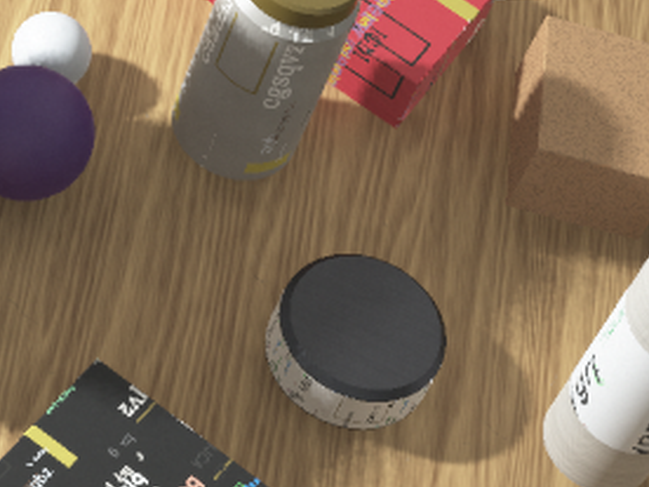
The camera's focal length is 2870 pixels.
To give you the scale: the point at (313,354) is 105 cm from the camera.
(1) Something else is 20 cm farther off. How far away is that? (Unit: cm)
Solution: 125 cm
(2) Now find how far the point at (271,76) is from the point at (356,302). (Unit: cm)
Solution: approximately 9 cm
